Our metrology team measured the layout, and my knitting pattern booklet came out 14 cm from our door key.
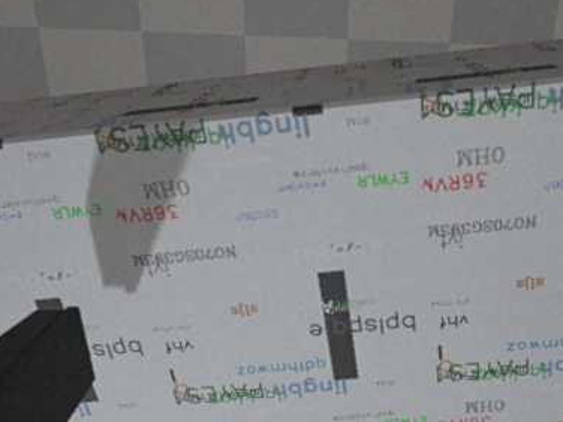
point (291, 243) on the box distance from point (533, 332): 5.2 cm
